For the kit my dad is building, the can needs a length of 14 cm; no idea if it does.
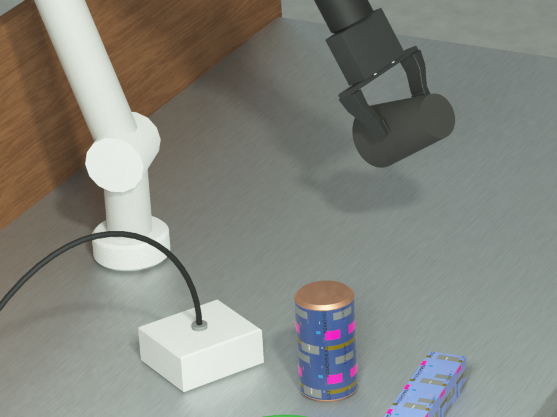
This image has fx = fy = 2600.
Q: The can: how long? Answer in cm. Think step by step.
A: Depth ≈ 286.8 cm
Endpoints: (323, 280), (330, 401)
Size in pixels = √((330 - 323)² + (401 - 280)²) = 121 px
Physical size = depth × size in pixels / focal length = 286.8 × 121 / 2600 = 13.3 cm
